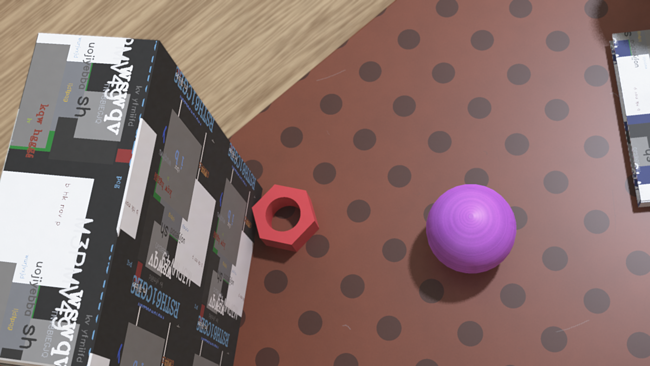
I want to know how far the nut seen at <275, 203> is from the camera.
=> About 0.61m.
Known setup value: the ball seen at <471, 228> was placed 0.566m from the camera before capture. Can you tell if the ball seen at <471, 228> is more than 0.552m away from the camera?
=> Yep.
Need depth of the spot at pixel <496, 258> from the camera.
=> About 0.576m.
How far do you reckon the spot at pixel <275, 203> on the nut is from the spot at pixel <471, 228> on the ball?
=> About 0.148m.
